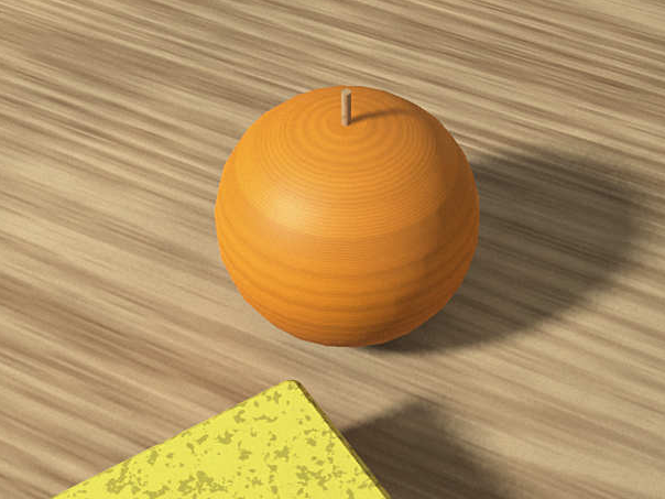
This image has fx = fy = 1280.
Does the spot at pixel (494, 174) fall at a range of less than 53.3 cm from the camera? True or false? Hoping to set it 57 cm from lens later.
true
